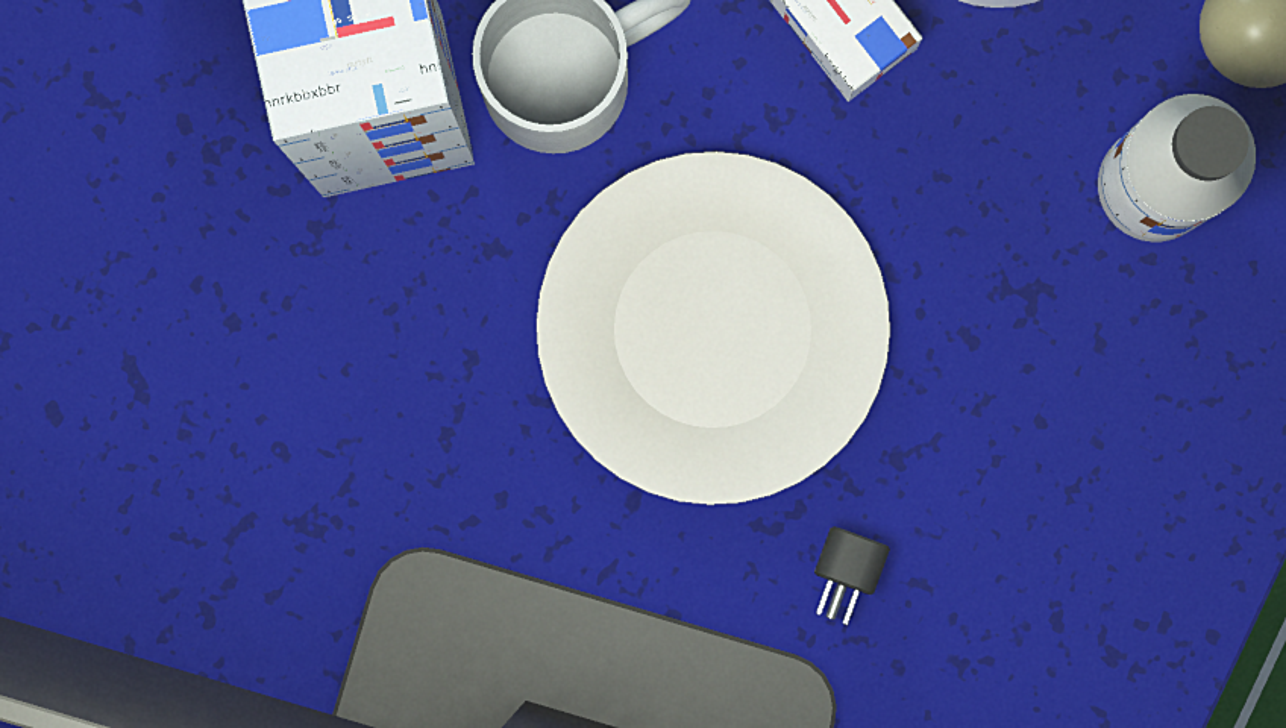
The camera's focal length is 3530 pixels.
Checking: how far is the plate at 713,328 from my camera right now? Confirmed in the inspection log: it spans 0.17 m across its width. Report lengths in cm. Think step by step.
Real span ≈ 17.0 cm (given)
Edge pixels: (556, 249), (869, 406)
Span in pixels = sqrt((869 - 556)^2 + (406 - 249)^2) = 350 px
Distance from the camera = focal length * real span / span in pixels = 3530 * 17.0 / 350 = 171.5 cm
